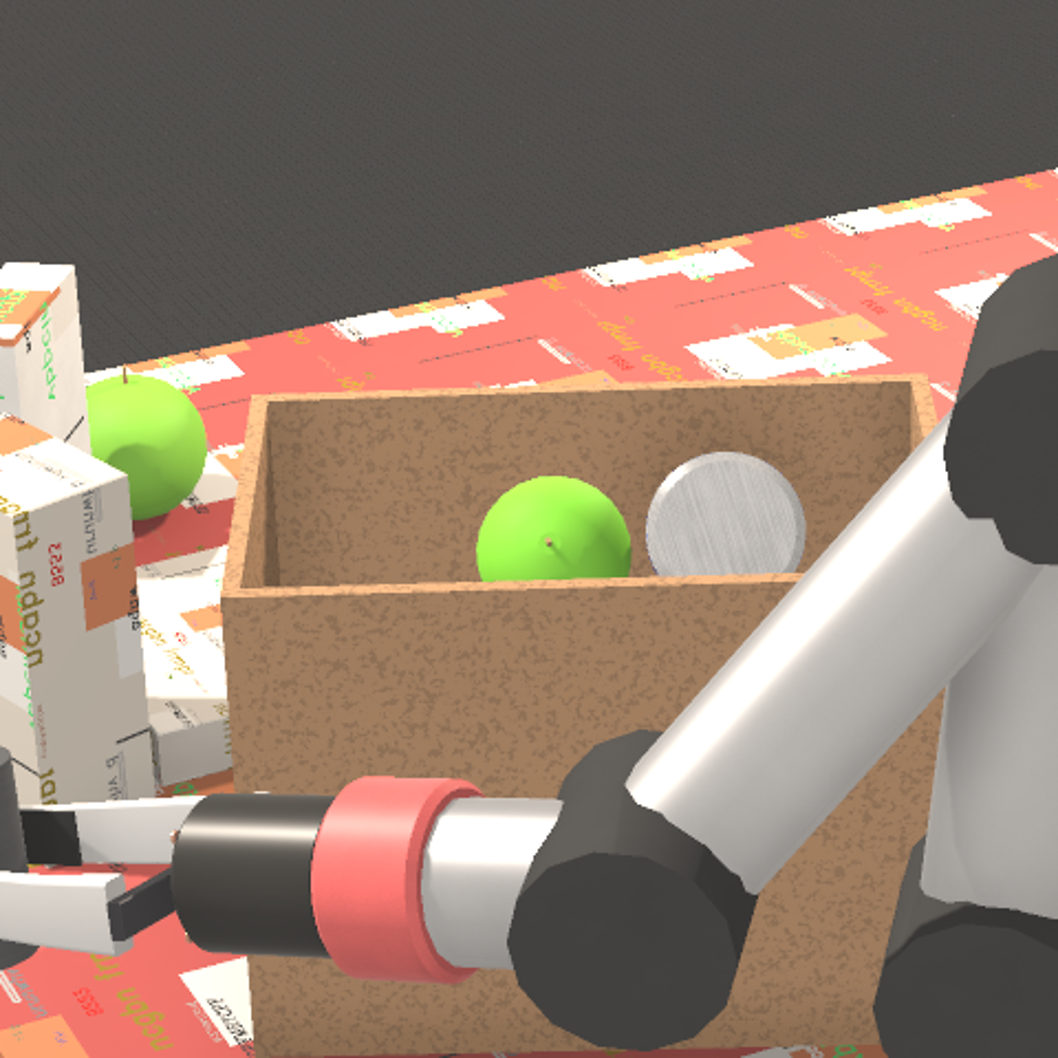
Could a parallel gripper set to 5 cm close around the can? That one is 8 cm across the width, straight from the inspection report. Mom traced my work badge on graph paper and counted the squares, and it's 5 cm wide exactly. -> Nope
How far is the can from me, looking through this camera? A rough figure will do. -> 203 cm
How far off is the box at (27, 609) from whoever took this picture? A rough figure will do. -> 220 cm
